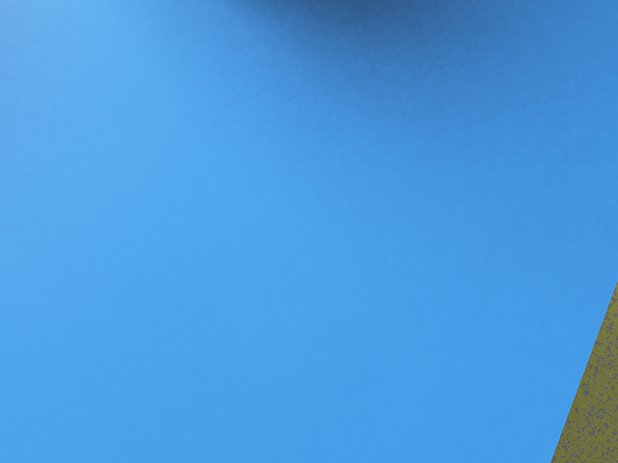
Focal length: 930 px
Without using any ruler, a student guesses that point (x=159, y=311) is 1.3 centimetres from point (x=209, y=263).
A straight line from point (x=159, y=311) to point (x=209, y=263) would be 1.6 centimetres long.
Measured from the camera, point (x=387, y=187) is 22 centimetres away.
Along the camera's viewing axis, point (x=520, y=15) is 22.5 centimetres out.
